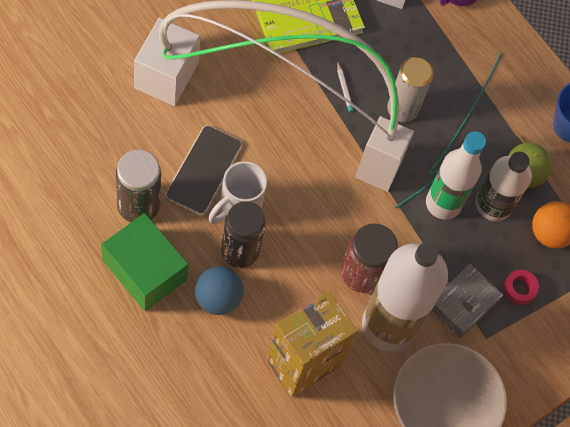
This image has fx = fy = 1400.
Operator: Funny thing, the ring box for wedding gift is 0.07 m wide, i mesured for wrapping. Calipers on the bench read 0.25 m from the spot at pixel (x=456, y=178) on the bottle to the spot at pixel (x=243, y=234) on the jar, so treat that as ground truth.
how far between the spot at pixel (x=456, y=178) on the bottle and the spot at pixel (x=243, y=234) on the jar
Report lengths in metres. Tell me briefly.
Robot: No need to estimate: it's 0.25 m.
